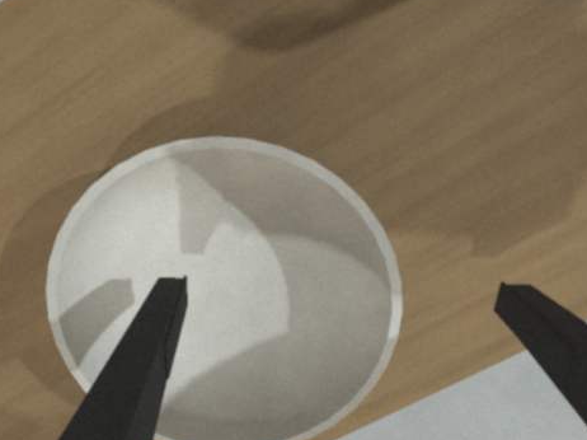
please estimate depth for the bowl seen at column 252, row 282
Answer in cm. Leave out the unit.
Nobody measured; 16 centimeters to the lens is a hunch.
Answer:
15.3
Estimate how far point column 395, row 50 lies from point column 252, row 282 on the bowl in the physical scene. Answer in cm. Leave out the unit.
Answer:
9.1
